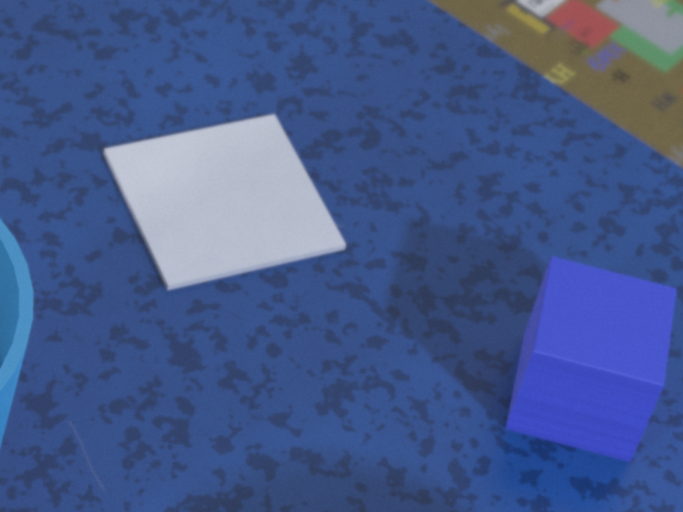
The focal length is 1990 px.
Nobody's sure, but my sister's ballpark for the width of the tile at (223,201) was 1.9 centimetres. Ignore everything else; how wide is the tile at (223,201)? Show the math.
Depth: about 59.6 cm
Edges: (134, 219), (310, 179)
Size in the image = sqrt((310 - 134)^2 + (219 - 179)^2) = 180 px
Actual size = depth * size in the image / focal length = 59.6 * 180 / 1990 = 5.4 cm
